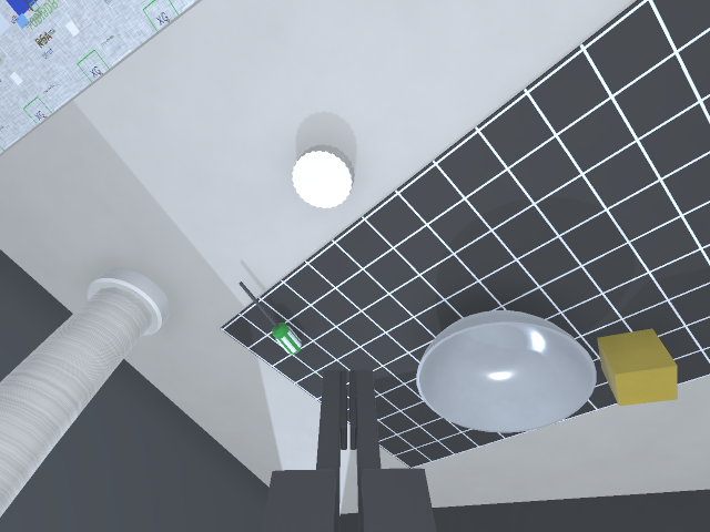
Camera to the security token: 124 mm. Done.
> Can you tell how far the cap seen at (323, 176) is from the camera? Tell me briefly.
That's 323 mm.
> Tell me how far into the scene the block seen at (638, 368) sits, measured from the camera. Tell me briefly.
352 mm from the camera.
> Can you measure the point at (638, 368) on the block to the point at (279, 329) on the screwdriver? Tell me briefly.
Straight line: 355 mm.
